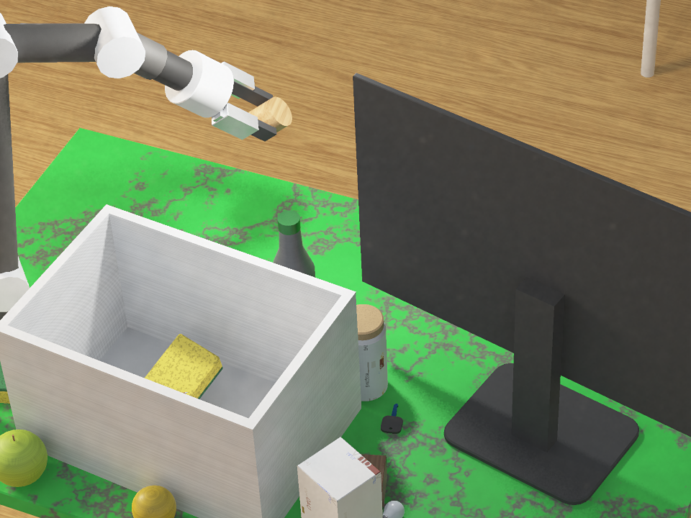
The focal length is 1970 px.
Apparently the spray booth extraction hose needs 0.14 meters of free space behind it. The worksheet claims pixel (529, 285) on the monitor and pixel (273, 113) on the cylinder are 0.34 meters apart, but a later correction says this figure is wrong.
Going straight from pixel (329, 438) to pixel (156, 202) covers 0.57 meters.
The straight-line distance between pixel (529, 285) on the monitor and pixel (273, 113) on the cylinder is 0.48 meters.
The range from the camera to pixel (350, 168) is 3.93 meters.
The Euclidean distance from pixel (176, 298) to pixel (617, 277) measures 0.66 meters.
